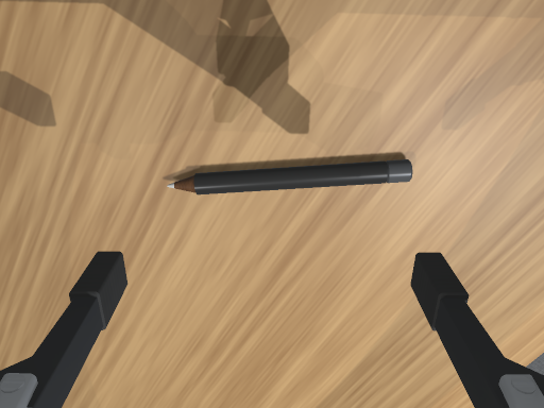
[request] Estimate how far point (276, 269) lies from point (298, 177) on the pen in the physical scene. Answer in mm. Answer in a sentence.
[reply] It comes to 63 millimeters.
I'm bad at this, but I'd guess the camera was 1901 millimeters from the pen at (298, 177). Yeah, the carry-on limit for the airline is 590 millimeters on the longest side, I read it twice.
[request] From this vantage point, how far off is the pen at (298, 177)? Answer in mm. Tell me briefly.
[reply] Around 207 millimeters.
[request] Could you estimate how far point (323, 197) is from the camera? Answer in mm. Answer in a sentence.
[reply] I'd say 223 millimeters.
